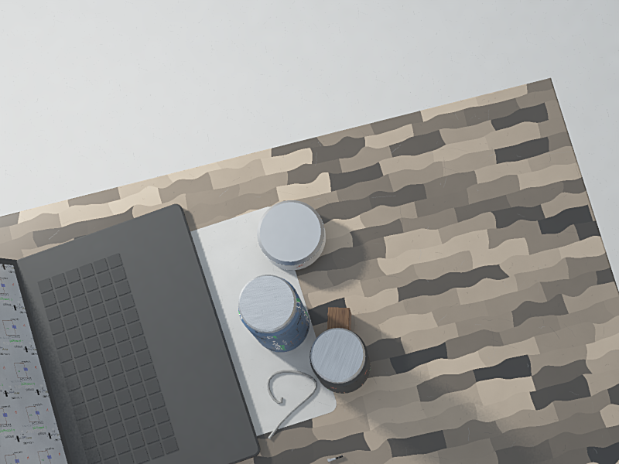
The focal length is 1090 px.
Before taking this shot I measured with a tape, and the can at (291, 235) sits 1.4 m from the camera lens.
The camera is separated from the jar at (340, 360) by 1.29 m.
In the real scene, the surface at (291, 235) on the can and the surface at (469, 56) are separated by 1.15 m, point to point.
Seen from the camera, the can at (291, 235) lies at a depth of 1.4 m.
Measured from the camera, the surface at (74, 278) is 1.44 m away.
